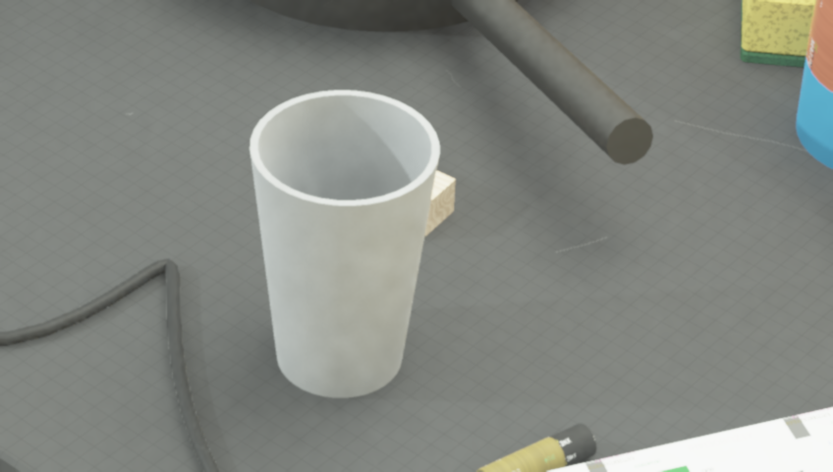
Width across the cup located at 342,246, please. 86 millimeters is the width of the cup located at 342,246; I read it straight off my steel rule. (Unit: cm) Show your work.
Real size ~ 8.6 cm, as given
There's nothing to calculate: the width is 8.6 cm.
